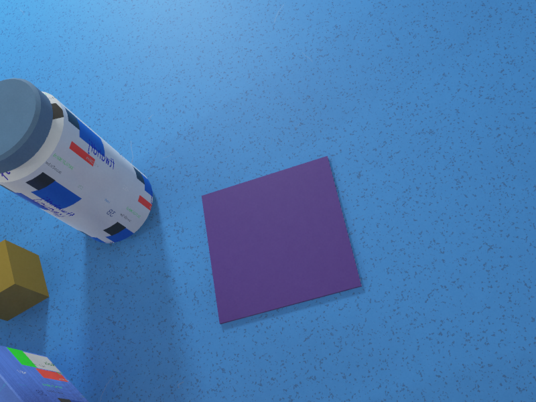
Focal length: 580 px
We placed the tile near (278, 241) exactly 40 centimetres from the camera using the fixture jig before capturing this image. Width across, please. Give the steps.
Depth = 40.0 cm, as given
Endpoints: (210, 256), (344, 221)
Apparent span = sqrt((344 - 210)^2 + (256 - 221)^2) = 138 px
Actual span = depth * apparent span / focal length = 40.0 * 138 / 580 = 9.5 cm
